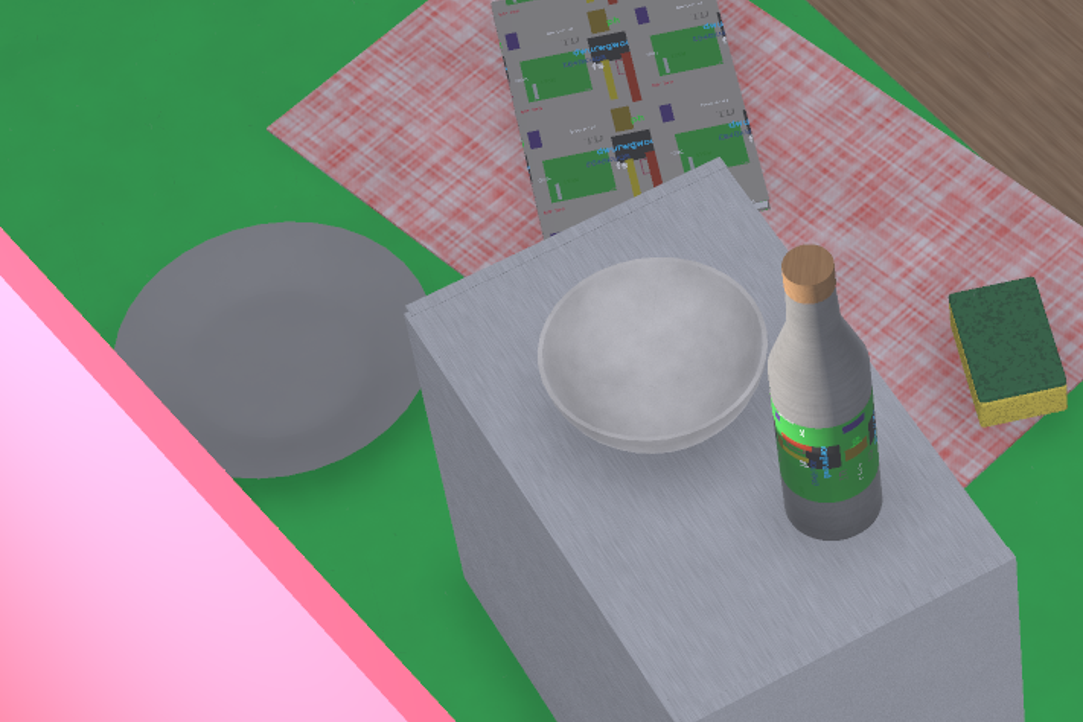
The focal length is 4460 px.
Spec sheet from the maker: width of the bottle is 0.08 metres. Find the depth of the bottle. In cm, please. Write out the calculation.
Real size = 8.0 cm (as stated)
Endpoints: (770, 398), (872, 386)
Apparent size = √((872 − 770)² + (398 − 386)²) = 103 px
Depth = focal length × real size ÷ apparent size = 4460 × 8.0 ÷ 103 = 346.4 cm
